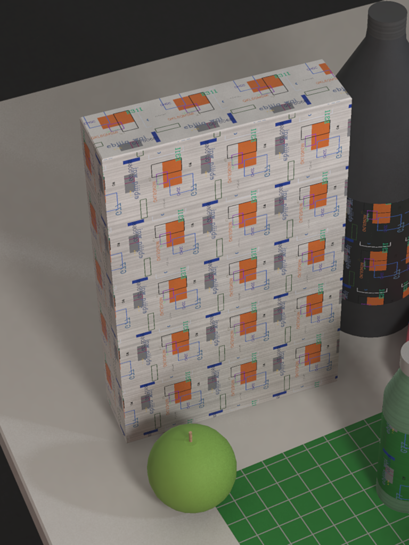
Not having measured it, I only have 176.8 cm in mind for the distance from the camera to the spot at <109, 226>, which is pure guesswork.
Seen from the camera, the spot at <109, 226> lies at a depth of 111.9 cm.
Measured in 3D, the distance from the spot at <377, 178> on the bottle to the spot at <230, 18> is 161.8 cm.
